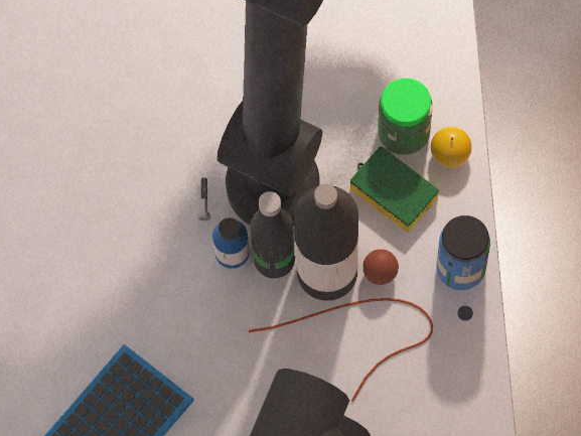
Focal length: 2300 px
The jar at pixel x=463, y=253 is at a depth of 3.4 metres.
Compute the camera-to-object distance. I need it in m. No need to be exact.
3.4 metres

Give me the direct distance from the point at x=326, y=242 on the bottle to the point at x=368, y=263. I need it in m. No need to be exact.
0.2 metres

